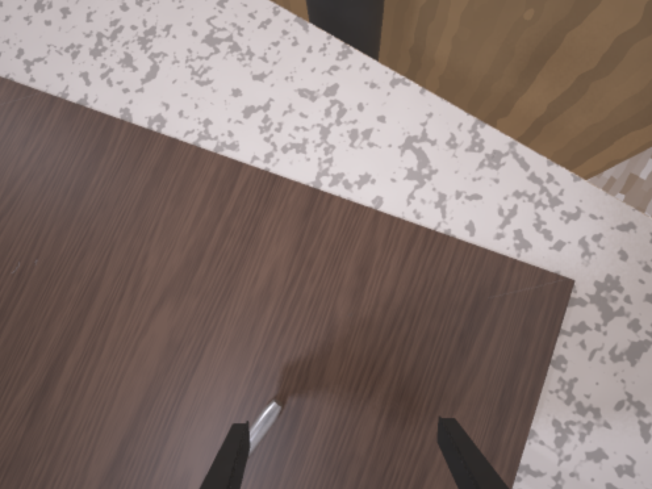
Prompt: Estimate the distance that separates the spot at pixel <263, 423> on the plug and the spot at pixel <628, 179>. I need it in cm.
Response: 114.4 cm

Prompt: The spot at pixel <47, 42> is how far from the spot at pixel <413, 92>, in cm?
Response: 24.6 cm

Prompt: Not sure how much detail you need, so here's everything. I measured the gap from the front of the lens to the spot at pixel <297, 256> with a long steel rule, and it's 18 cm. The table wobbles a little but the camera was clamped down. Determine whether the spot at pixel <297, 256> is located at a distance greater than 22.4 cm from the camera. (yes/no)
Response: No

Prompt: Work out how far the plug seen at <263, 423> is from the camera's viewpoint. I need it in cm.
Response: 15.9 cm

